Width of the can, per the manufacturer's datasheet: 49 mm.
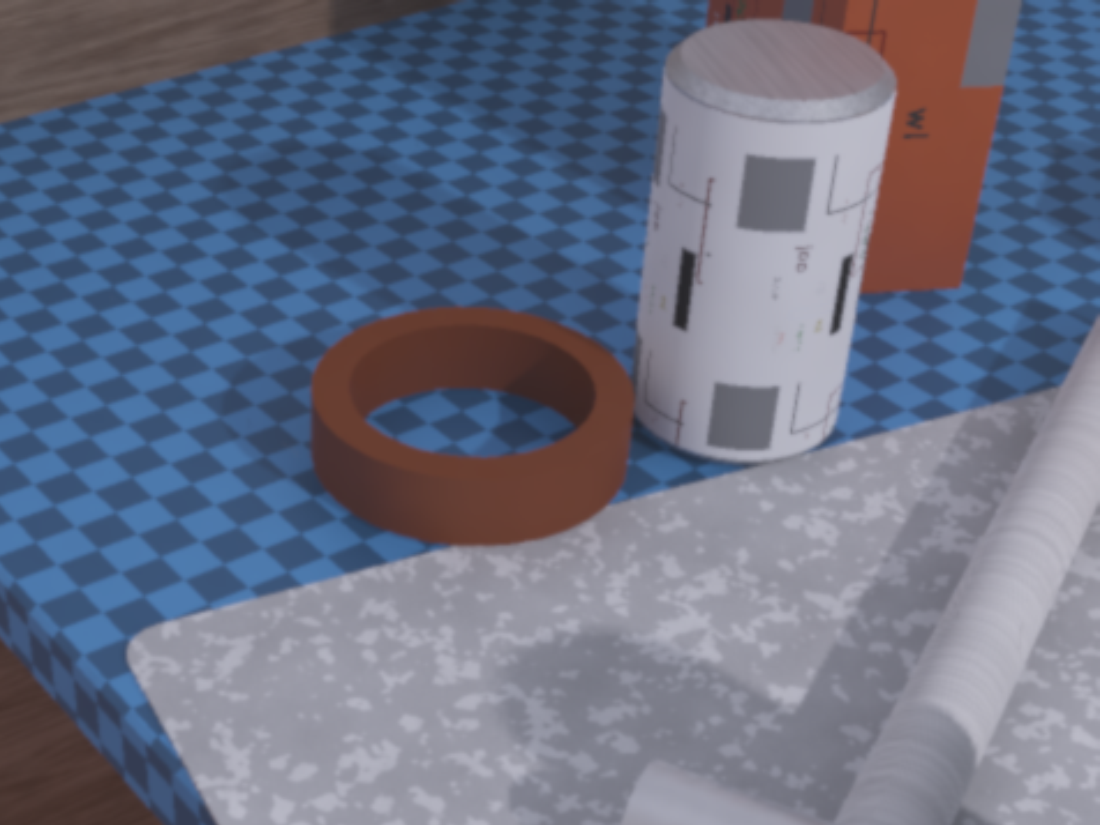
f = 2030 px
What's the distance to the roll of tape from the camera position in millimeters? 451 mm
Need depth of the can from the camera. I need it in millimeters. 449 mm
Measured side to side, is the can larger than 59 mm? Nope
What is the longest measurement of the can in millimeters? 102 mm
